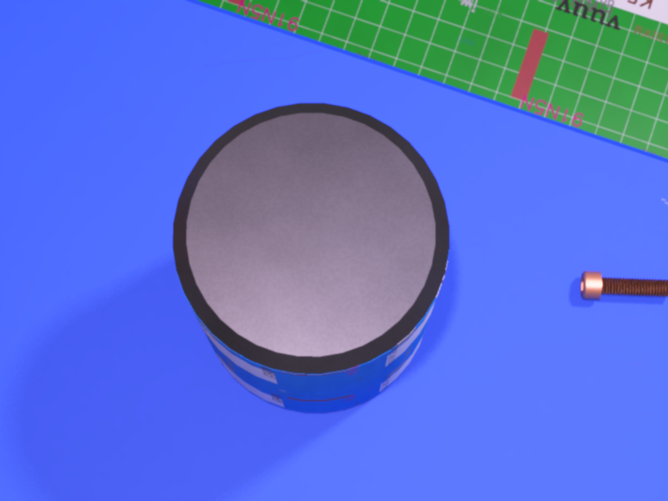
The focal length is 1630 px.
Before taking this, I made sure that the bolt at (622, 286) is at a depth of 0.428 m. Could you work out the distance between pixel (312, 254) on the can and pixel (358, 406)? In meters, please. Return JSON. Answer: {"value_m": 0.092}
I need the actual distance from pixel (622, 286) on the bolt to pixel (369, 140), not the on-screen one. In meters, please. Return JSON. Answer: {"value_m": 0.108}
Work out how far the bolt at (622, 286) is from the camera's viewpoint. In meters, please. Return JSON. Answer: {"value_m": 0.428}
